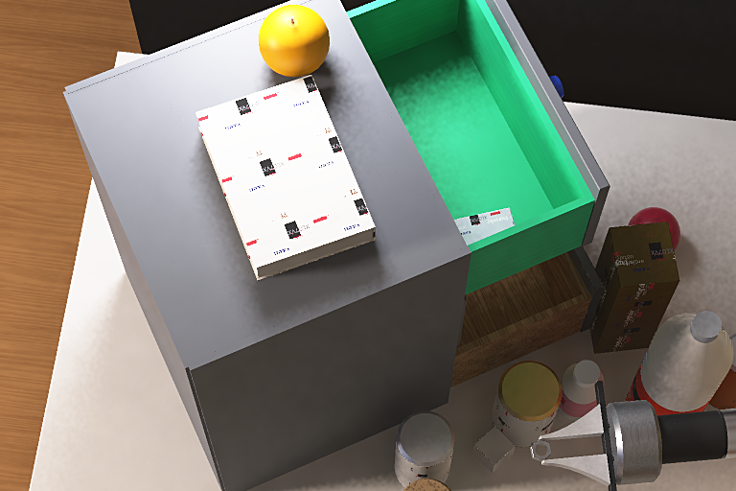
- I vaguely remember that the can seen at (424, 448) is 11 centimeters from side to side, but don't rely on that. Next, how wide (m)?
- 0.06 meters
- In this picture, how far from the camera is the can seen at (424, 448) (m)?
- 1.82 meters
